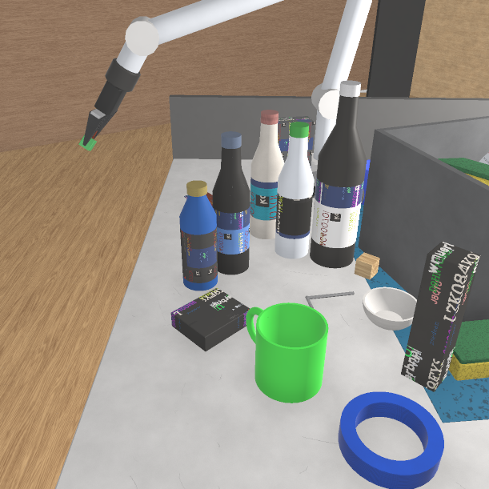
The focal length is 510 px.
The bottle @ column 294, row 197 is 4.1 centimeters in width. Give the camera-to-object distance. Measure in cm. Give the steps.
Actual span ≈ 4.1 cm (from the question)
Edges: (278, 188), (312, 191)
Span in pixels = √((312 − 278)² + (191 − 188)²) = 34 px
Depth = focal length × actual span / span in pixels = 510 × 4.1 / 34 = 61.5 cm
